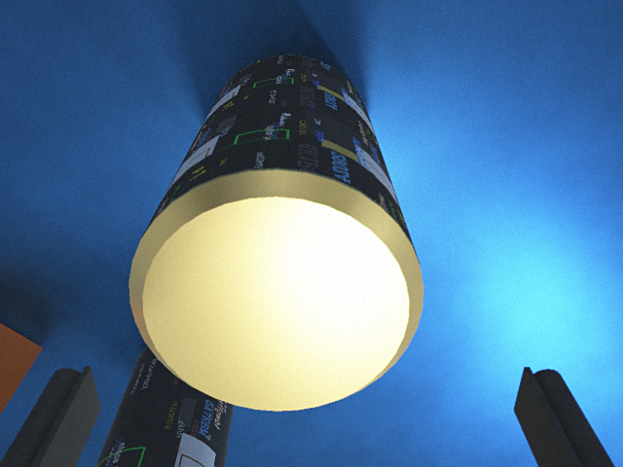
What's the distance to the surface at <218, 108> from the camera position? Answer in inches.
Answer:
6.6in
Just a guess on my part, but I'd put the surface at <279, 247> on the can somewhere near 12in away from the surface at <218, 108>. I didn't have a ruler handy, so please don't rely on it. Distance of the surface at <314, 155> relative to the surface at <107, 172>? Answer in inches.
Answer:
5.8in
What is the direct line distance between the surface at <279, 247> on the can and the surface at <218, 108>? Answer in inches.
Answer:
2.9in
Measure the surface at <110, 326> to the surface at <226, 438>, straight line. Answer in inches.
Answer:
3.3in
